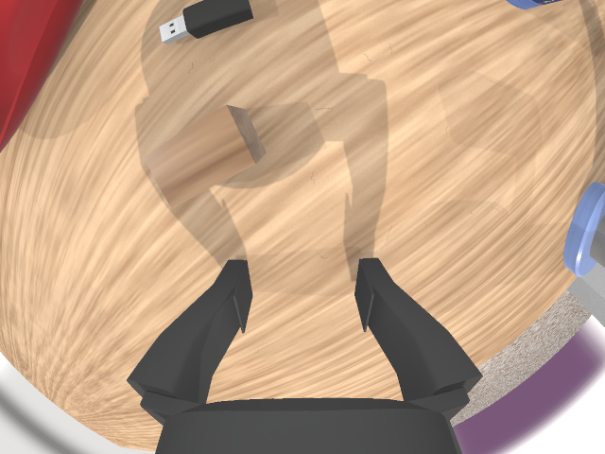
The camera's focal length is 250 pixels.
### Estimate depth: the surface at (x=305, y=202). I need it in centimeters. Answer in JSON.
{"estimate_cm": 10.7}

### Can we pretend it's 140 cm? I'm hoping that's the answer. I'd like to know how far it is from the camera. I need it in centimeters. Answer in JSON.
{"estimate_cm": 10.7}

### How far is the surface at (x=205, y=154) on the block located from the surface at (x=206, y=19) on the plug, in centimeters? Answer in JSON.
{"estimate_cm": 5.4}

